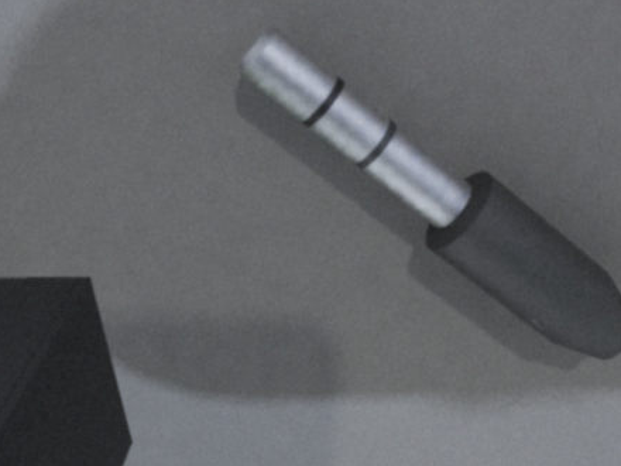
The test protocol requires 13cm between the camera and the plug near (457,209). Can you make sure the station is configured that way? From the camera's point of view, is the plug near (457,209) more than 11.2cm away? no
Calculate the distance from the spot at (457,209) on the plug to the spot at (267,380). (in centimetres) 4.2cm
